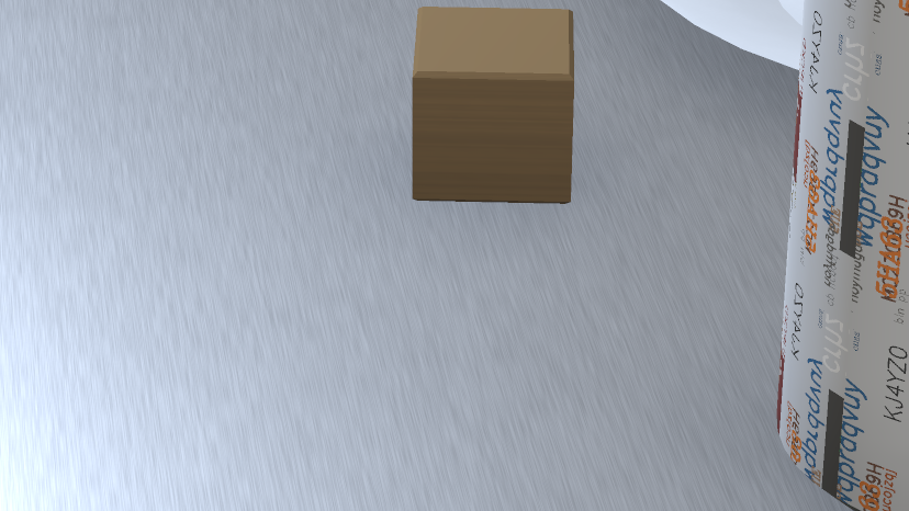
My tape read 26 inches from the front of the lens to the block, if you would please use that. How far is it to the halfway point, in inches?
13 inches
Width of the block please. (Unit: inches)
1.3 inches
